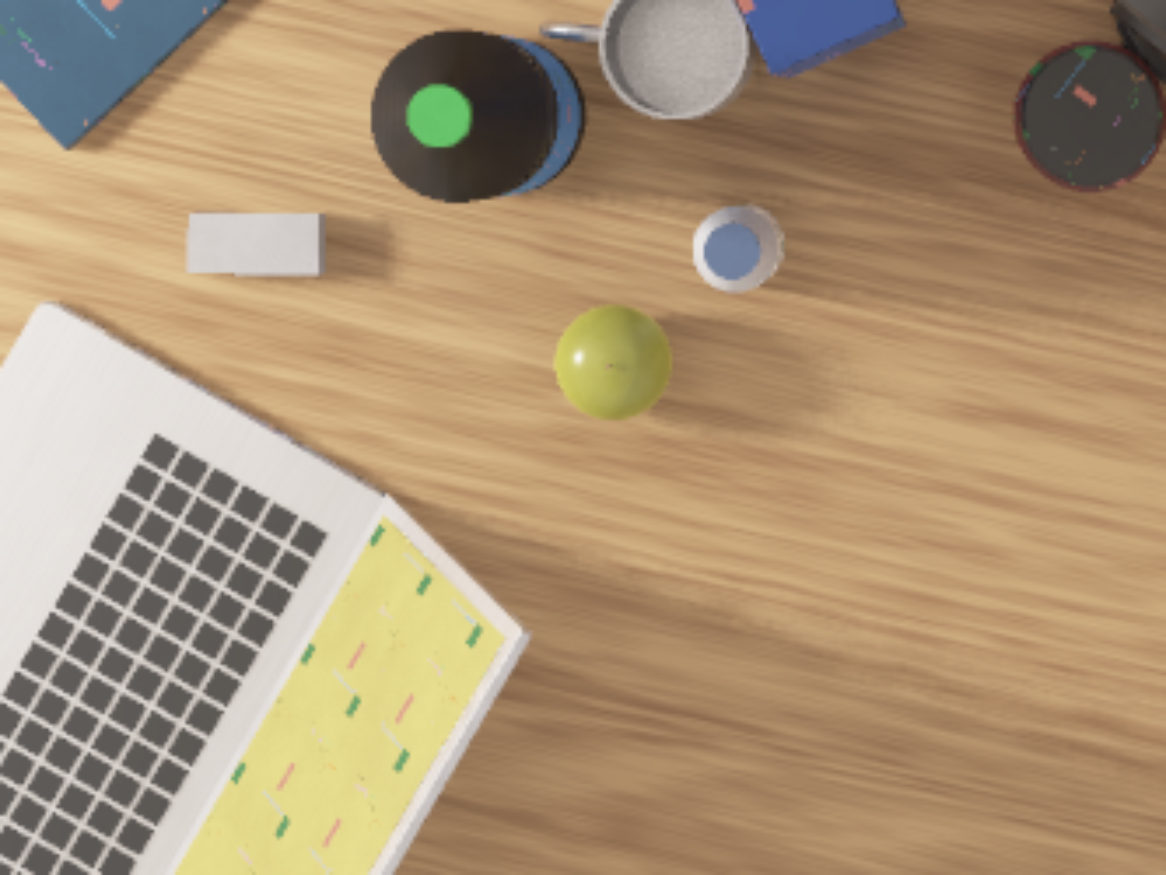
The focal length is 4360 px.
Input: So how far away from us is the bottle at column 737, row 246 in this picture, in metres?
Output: 2.32 m.
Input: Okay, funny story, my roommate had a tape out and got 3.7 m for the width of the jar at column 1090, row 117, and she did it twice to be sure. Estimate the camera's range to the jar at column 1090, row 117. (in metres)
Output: 2.29 m.
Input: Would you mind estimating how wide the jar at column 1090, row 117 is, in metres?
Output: It looks closer to 0.08 m, so I'd double-check that 3.7 m.
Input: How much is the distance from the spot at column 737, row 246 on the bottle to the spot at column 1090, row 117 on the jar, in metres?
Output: 0.2 m.
